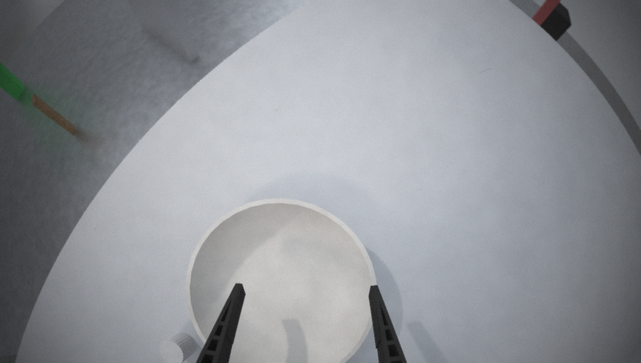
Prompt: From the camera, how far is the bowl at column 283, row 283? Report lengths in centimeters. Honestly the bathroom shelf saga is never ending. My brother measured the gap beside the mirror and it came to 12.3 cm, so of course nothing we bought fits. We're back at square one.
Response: 16.6

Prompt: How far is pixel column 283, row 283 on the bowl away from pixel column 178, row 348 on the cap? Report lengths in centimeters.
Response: 8.8

